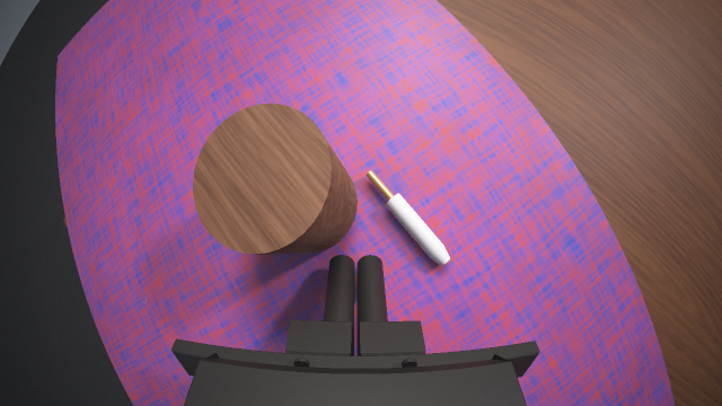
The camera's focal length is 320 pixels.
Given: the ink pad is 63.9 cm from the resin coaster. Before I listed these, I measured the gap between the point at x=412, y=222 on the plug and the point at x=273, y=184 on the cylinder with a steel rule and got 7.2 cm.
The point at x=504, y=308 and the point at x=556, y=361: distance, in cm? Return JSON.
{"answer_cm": 4.8}
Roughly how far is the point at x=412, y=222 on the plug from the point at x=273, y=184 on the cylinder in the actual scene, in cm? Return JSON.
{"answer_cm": 7.2}
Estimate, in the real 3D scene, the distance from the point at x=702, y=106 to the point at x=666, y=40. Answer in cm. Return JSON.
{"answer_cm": 6.3}
